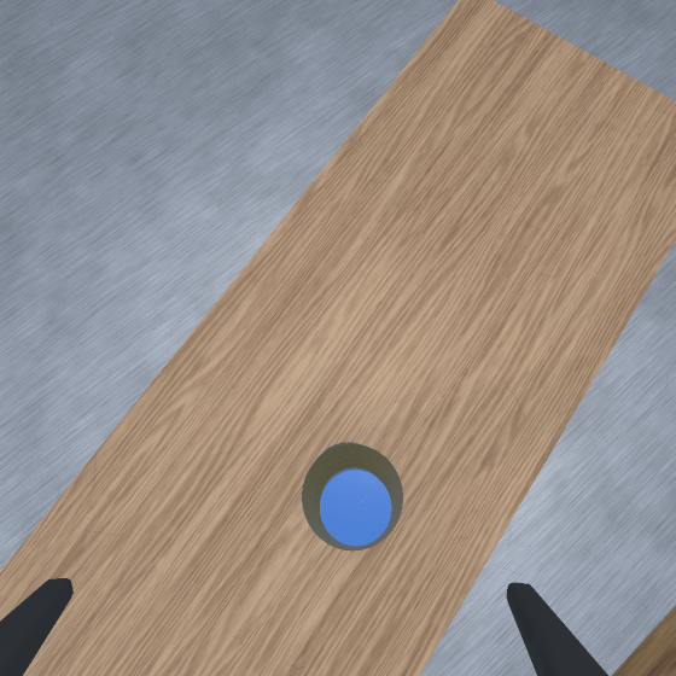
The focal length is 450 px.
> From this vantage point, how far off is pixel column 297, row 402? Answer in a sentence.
The z-distance from the camera to pixel column 297, row 402 is 312 millimeters.
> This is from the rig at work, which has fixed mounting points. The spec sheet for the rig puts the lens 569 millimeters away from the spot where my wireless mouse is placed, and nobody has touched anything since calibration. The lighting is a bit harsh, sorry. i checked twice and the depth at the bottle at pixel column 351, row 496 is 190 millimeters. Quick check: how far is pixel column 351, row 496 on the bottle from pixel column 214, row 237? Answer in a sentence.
Measured point to point, pixel column 351, row 496 on the bottle and pixel column 214, row 237 are 234 millimeters apart.
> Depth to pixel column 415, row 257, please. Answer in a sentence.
Along the camera's viewing axis, pixel column 415, row 257 is 339 millimeters out.
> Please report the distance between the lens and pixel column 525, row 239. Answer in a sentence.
The distance between the lens and pixel column 525, row 239 is 343 millimeters.
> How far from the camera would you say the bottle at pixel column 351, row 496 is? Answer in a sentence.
The bottle at pixel column 351, row 496 is at a depth of 190 millimeters.
